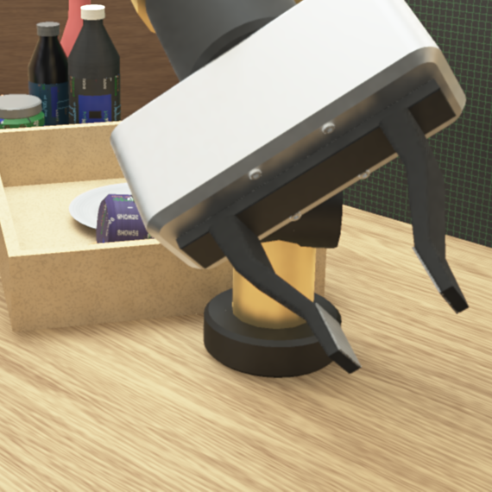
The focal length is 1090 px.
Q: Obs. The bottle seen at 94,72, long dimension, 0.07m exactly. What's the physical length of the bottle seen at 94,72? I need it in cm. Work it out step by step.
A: Physical size ≈ 7.0 cm (given)
No estimate is needed, so the answer is 7.0 cm.
